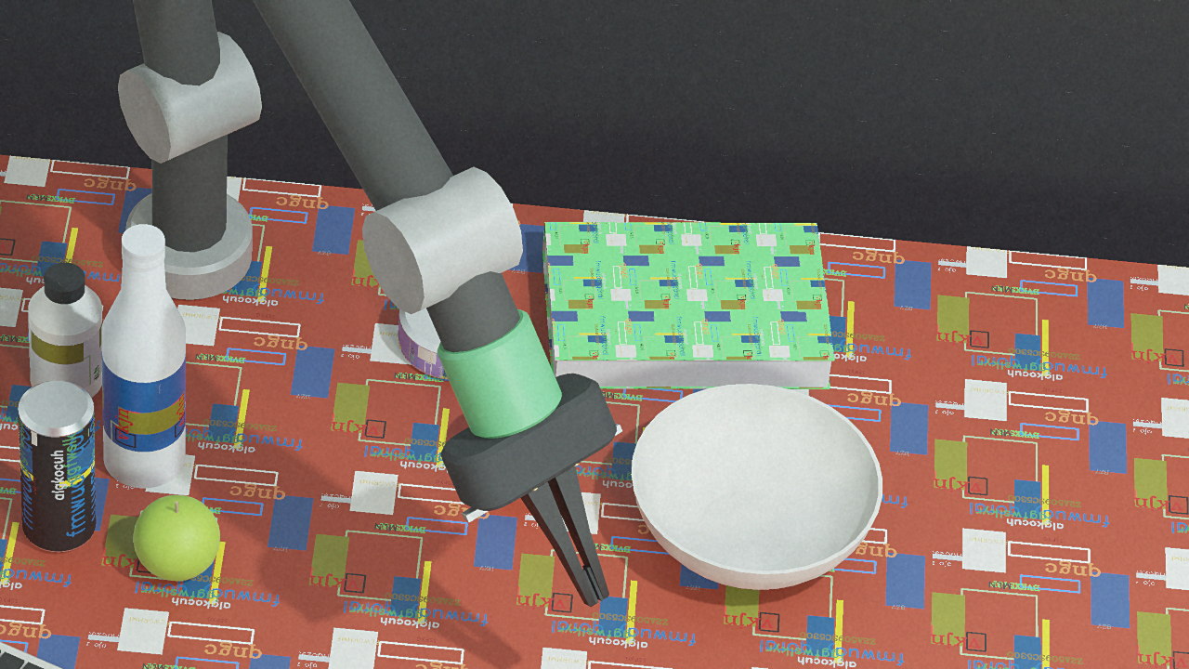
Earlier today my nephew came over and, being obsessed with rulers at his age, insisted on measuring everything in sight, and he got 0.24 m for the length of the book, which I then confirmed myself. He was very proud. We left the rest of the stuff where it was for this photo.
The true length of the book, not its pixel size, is 0.24 m.
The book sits 3.89 m from the camera.
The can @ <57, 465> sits 3.62 m from the camera.
